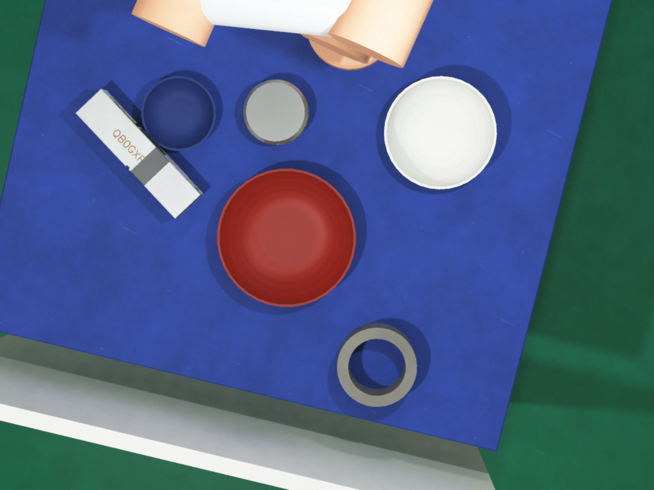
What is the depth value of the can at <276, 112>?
5.2 feet
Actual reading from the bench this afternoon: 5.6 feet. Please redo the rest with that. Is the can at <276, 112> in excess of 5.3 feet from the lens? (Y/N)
Y
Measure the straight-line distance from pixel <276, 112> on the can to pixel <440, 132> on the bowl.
0.8 feet
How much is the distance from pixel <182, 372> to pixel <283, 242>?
0.8 feet
